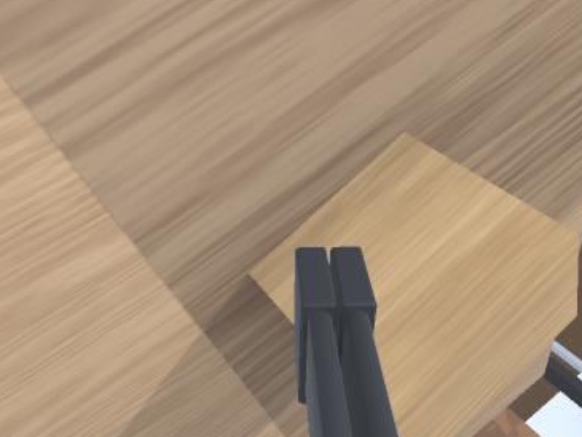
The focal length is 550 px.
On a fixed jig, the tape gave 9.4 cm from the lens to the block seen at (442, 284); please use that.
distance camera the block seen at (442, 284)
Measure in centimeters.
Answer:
9.4 cm
